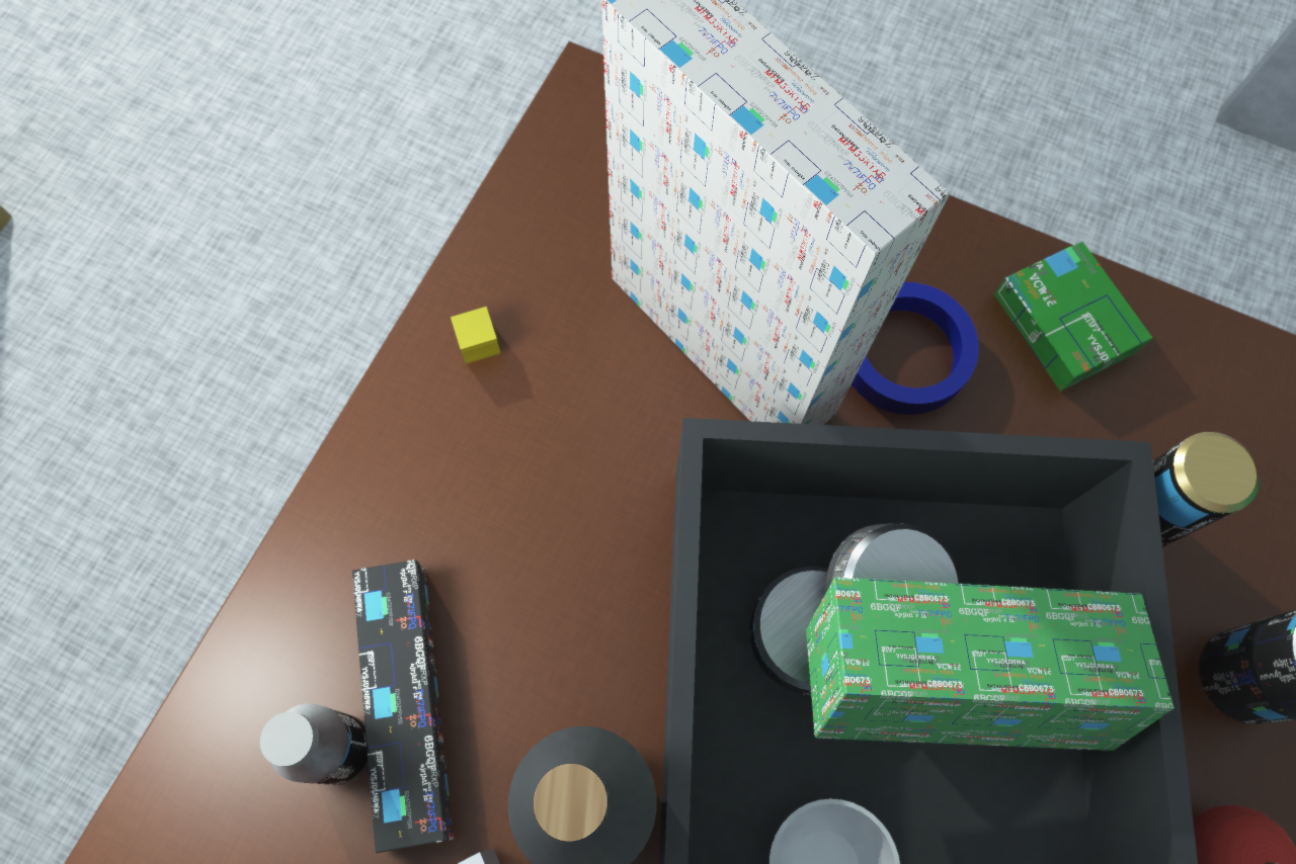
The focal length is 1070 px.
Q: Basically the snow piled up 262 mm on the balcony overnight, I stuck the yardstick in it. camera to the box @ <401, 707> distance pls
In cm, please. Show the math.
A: Real span ≈ 5.0 cm
Endpoints: (363, 709), (439, 701)
Span in pixels = √((439 - 363)² + (709 - 701)²) = 76 px
Distance from the camera = focal length × real span / span in pixels = 1070 × 5.0 / 76 = 70.4 cm
